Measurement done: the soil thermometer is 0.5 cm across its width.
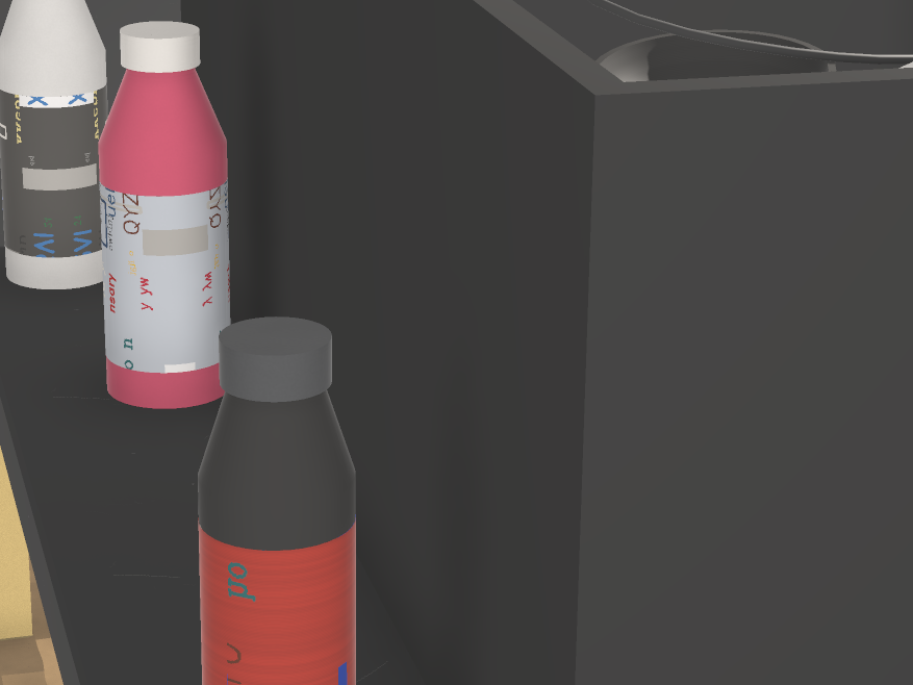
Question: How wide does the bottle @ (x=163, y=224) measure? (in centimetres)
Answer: ~4.8 cm

